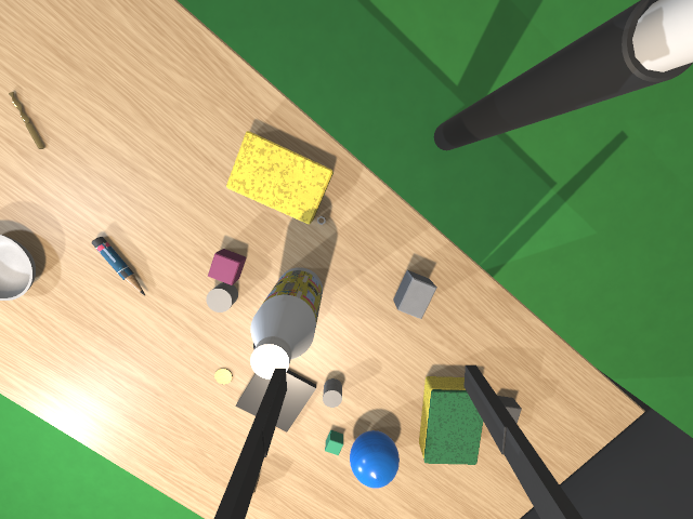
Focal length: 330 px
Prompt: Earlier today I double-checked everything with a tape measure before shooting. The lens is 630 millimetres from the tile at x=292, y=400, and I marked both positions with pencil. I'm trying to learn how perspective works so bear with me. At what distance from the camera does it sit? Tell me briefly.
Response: That's 630 millimetres.

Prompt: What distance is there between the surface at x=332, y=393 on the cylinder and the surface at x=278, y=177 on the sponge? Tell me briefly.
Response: Straight line: 385 millimetres.

